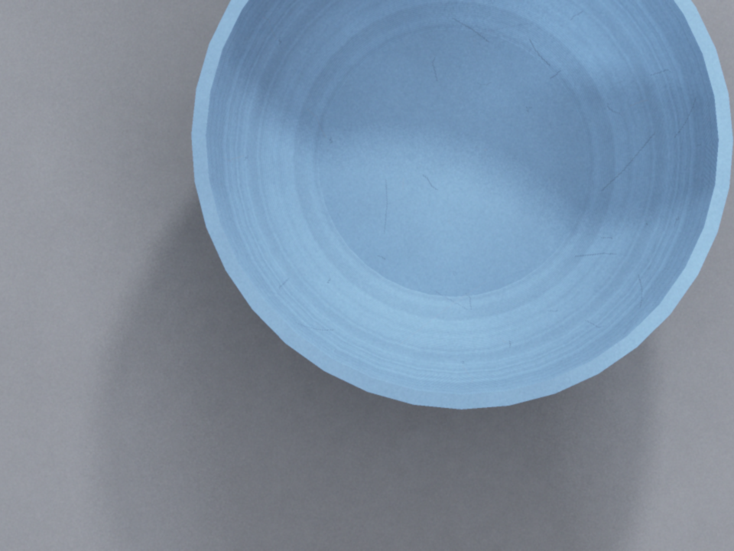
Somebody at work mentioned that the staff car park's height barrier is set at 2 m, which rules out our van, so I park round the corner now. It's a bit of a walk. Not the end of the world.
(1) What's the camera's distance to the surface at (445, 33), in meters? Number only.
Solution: 0.475
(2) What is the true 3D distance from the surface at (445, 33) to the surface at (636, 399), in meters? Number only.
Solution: 0.093
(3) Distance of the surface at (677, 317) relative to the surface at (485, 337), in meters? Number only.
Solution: 0.046
